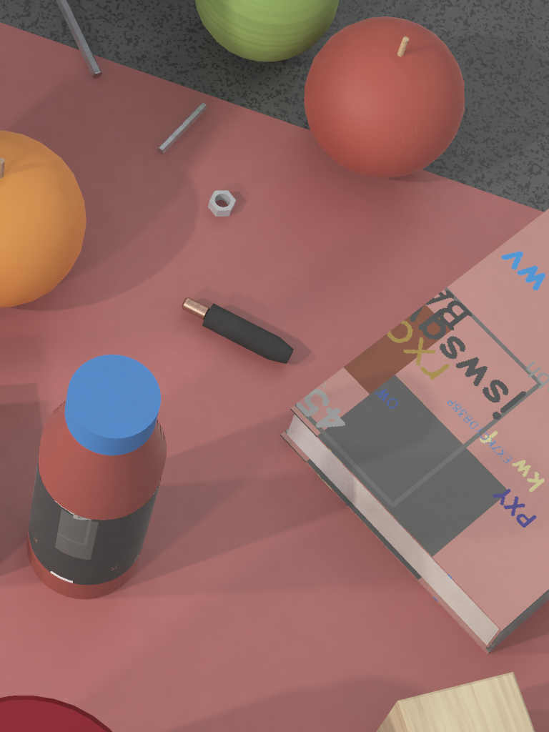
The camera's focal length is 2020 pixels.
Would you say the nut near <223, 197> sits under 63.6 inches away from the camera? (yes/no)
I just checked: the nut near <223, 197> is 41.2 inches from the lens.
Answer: yes
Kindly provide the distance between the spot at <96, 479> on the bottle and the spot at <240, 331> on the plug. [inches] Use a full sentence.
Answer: The spot at <96, 479> on the bottle and the spot at <240, 331> on the plug are 7.6 inches apart.
